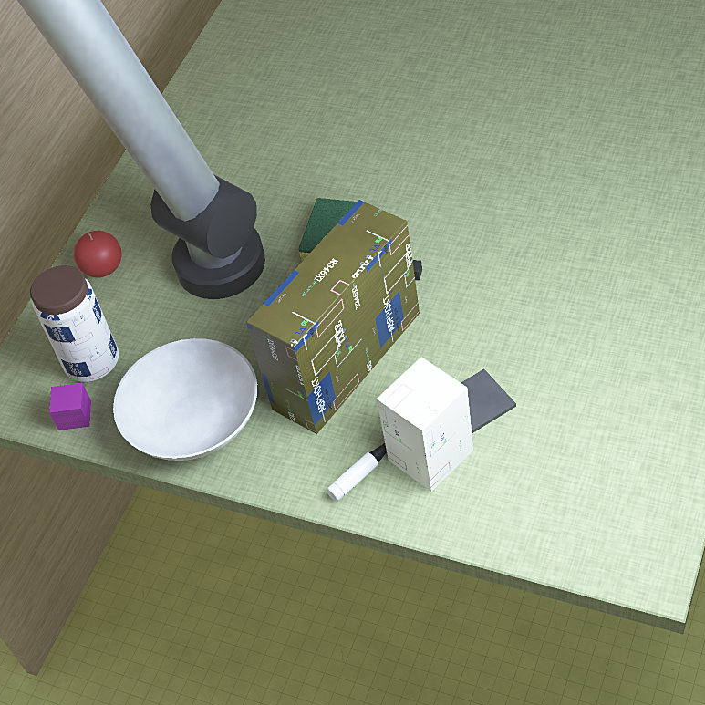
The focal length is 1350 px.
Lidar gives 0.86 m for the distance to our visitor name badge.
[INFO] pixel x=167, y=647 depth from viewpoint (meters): 2.36
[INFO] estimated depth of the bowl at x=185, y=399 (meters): 1.62
